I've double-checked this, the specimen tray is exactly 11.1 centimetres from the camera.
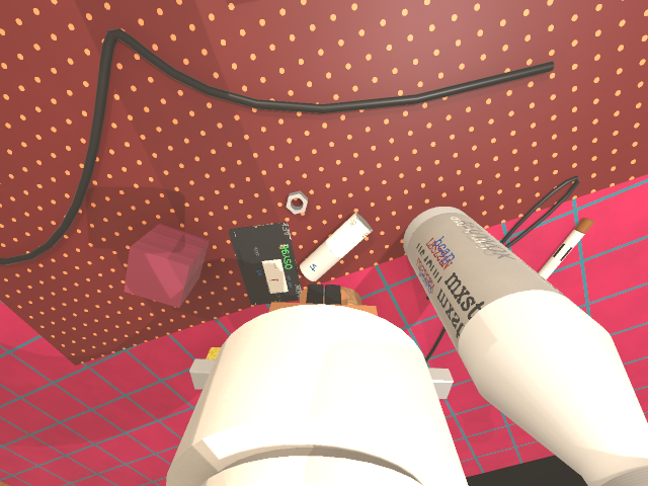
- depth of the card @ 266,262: 27.2 centimetres.
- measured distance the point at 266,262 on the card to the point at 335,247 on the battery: 7.1 centimetres.
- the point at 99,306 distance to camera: 29.5 centimetres.
